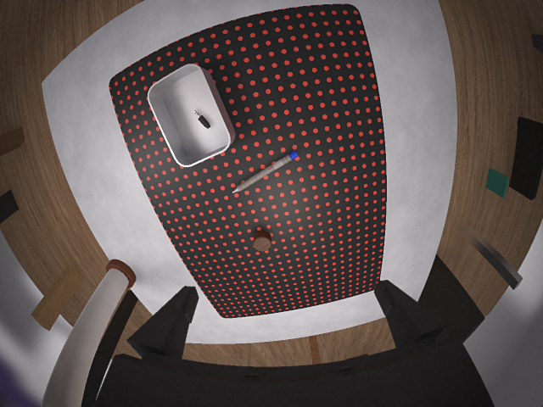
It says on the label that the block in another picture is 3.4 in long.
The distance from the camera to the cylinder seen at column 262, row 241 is 14.5 in.
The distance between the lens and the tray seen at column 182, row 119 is 11.4 in.
